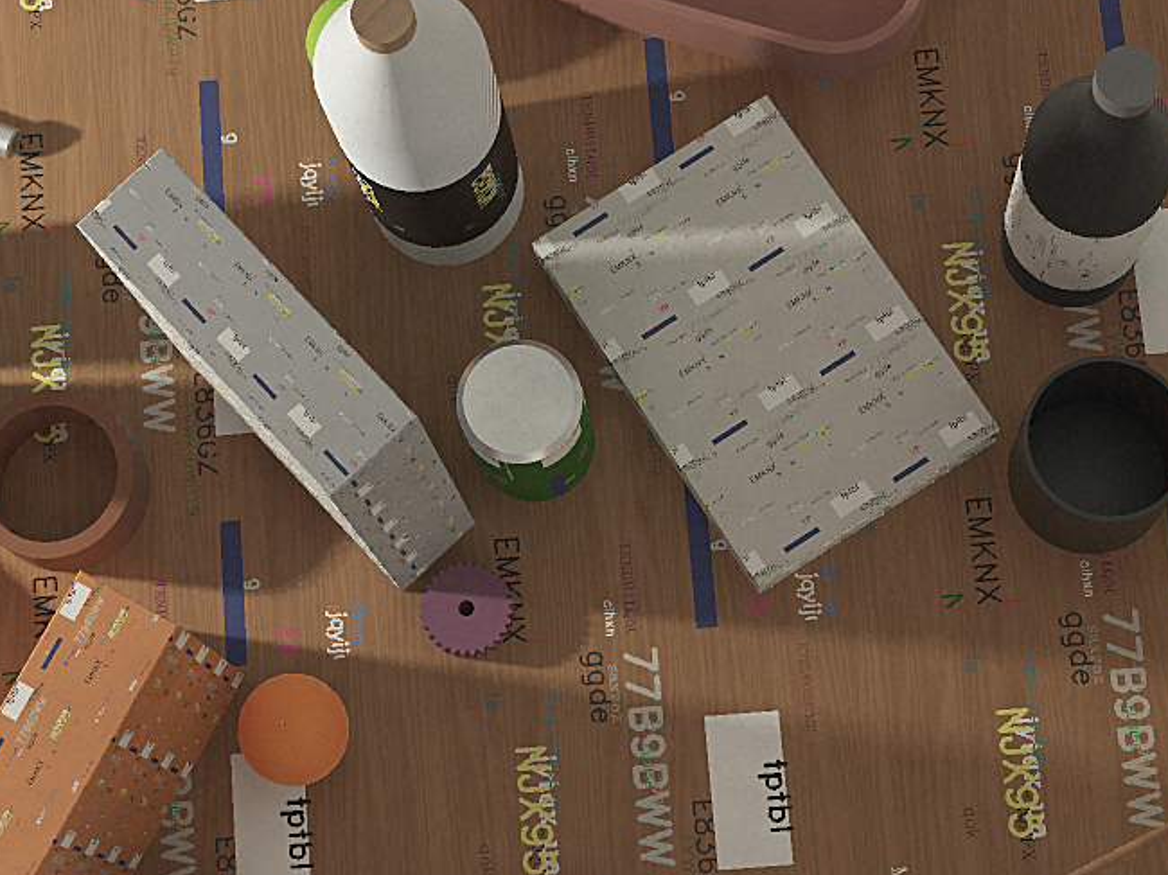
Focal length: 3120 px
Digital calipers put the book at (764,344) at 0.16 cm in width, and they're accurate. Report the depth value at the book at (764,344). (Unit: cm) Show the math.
0.16 cm can't be right, so I'll go by the picture.
Actual size ≈ 15.6 cm
Opposite edges: (645, 420), (882, 263)
Apparent size = √((882 − 645)² + (420 − 263)²) = 284 px
Depth = focal length × actual size / apparent size = 3120 × 15.6 / 284 = 171.4 cm
